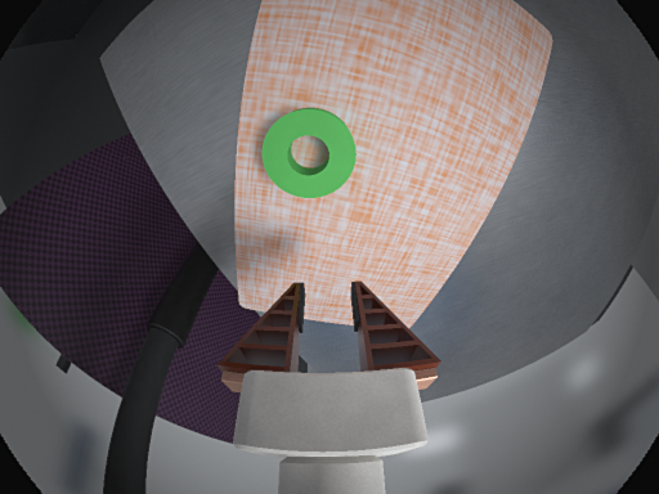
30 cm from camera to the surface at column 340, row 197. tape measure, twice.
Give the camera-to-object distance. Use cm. 30
